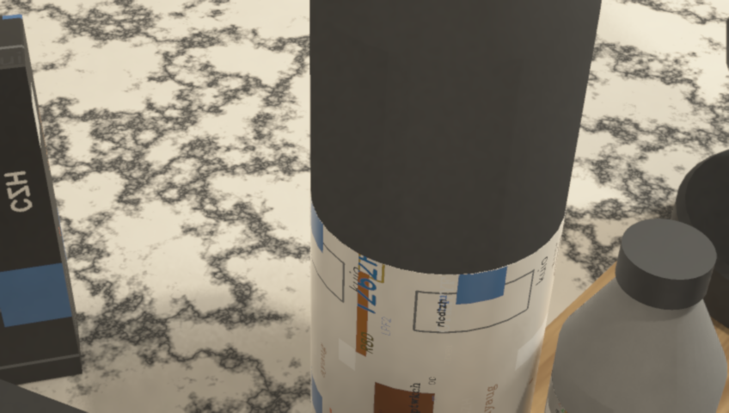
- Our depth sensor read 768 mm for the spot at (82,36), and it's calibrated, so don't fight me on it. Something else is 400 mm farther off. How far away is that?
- 1168 mm
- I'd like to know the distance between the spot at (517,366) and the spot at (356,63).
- About 136 mm
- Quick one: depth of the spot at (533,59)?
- About 313 mm
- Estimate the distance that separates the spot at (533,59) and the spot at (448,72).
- About 24 mm
